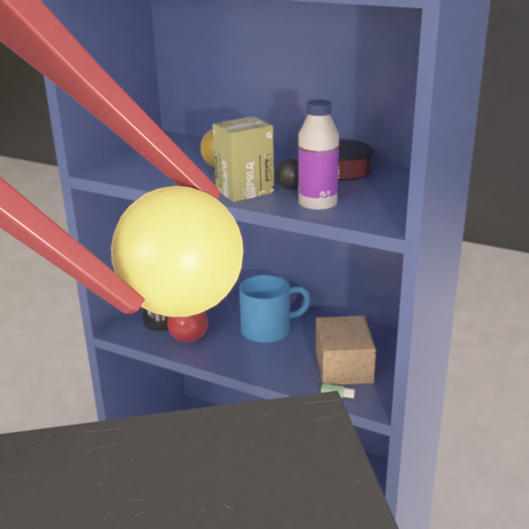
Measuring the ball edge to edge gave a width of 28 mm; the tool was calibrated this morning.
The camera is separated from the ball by 164 mm.
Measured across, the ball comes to 28 mm.
